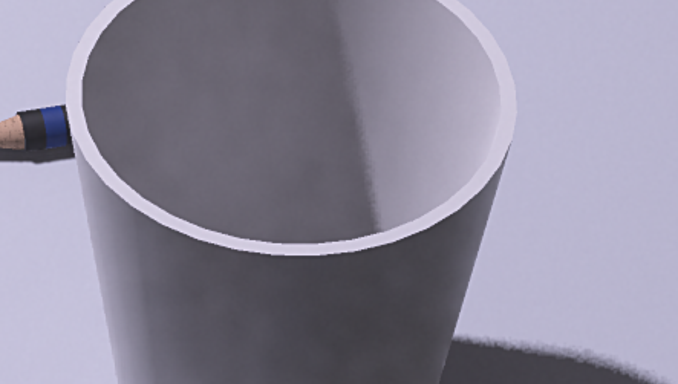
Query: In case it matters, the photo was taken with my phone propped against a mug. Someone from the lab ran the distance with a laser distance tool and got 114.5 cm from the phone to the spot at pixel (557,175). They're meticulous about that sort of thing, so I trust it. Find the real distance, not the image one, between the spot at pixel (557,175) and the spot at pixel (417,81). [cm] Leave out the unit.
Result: 9
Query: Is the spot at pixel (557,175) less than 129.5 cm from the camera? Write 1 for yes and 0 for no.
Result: 1
